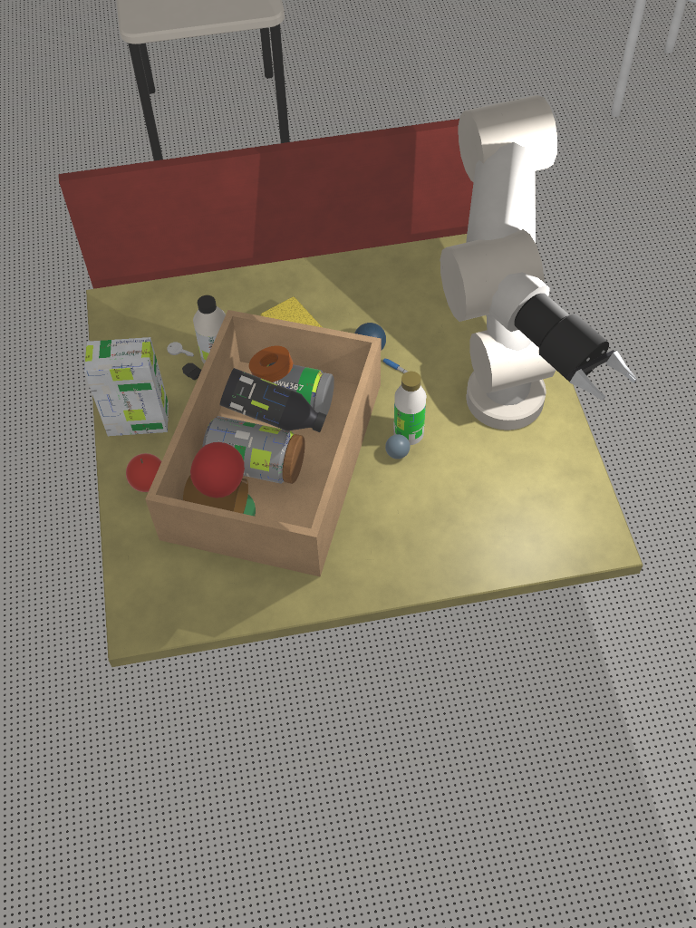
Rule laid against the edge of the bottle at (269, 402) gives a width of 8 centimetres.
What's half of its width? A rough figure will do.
4 centimetres
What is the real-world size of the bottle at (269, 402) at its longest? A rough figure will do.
21 centimetres
